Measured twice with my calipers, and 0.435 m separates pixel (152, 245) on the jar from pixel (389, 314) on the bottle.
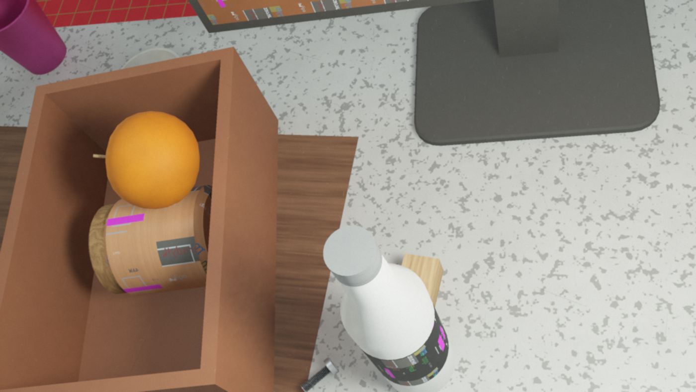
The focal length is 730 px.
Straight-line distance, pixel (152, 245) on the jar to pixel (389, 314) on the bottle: 0.435 m.
